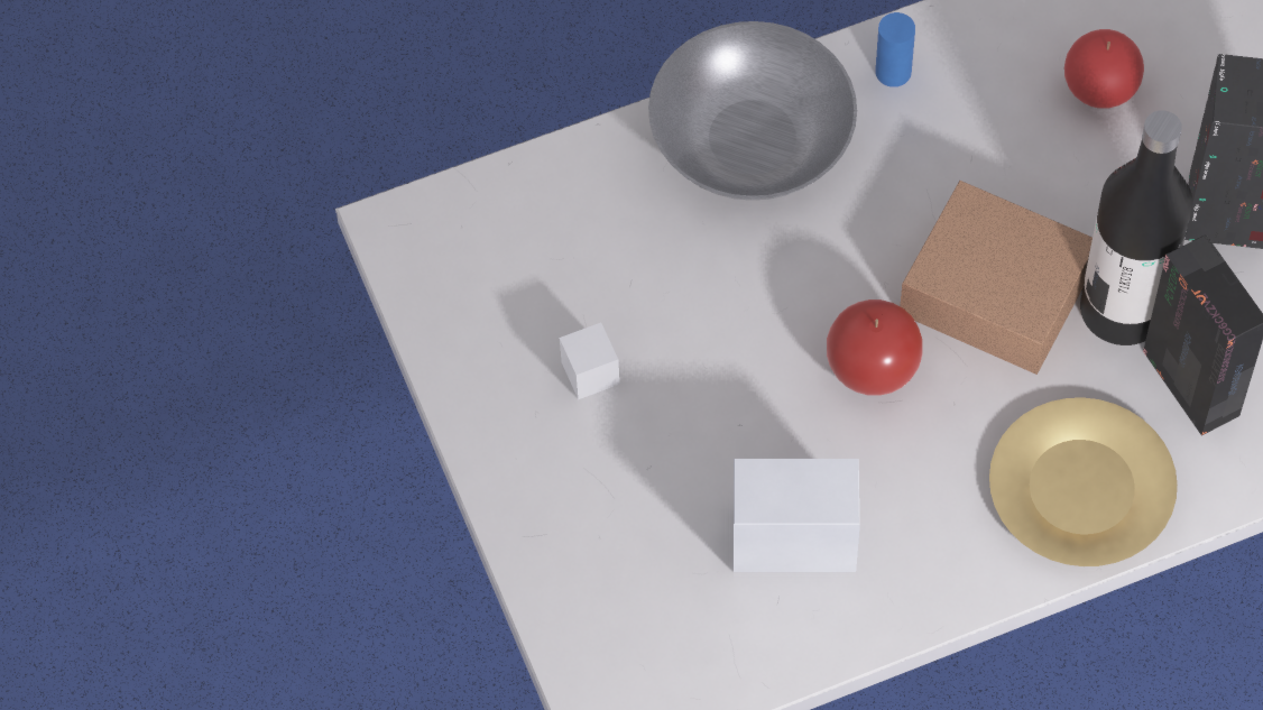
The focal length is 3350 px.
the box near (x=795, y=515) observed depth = 2.75 meters
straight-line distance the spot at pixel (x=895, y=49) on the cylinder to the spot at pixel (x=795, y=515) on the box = 0.49 meters
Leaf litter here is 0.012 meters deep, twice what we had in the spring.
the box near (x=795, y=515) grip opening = 0.1 meters
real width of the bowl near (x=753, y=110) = 0.19 meters
